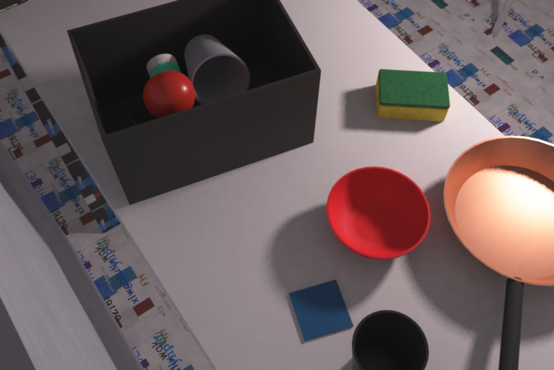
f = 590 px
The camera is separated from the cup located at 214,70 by 927 mm.
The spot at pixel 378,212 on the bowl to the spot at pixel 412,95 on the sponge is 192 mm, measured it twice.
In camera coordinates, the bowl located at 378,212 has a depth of 812 mm.
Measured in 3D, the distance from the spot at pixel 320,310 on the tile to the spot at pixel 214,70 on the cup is 373 mm.
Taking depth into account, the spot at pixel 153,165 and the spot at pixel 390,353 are 377 mm apart.
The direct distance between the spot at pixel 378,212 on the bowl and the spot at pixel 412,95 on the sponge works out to 192 mm.
